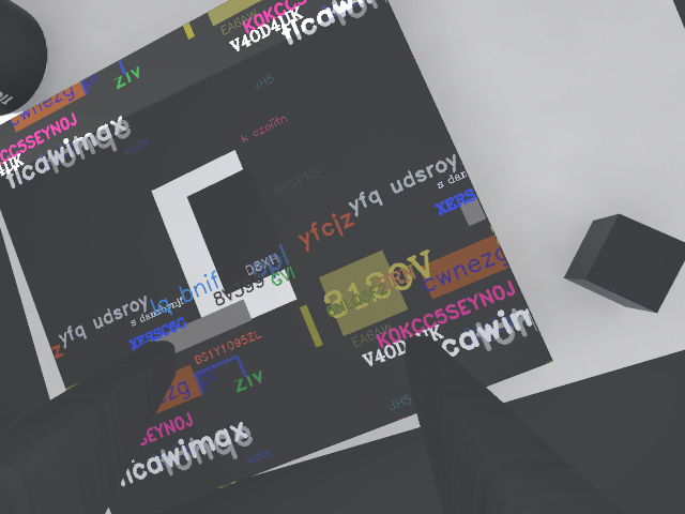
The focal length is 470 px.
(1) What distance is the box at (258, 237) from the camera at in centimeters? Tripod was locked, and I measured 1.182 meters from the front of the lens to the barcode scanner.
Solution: 21.9 centimeters.
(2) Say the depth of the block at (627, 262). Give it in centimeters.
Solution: 19.3 centimeters.
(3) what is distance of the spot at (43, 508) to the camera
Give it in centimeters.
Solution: 6 centimeters.
